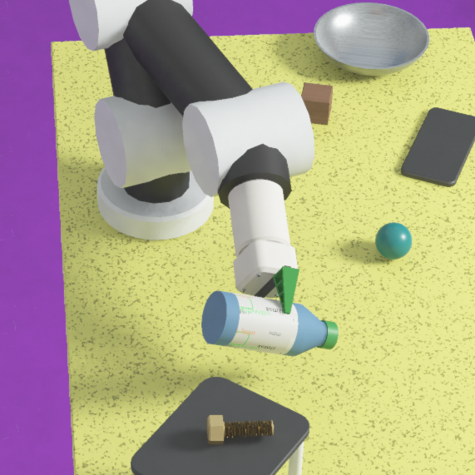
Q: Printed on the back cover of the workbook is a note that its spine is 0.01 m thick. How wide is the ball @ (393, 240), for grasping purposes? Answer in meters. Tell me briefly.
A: Just about 0.04 m.
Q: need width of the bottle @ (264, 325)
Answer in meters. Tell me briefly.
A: It's about 0.05 m across.
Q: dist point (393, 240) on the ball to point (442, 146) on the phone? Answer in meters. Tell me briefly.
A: I'd say 0.23 m.
